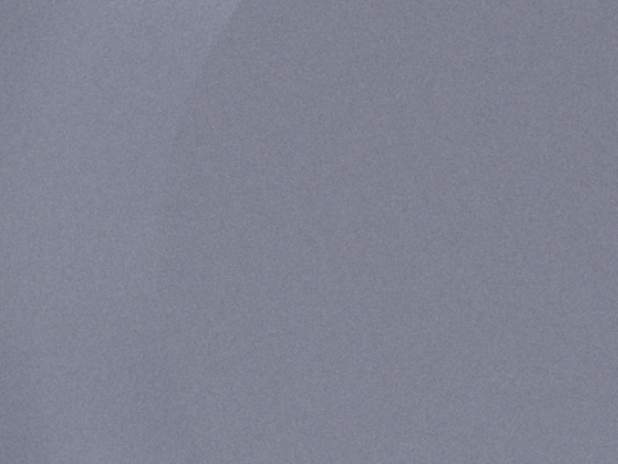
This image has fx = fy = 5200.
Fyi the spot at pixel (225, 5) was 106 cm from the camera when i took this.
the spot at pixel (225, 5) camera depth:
106 cm
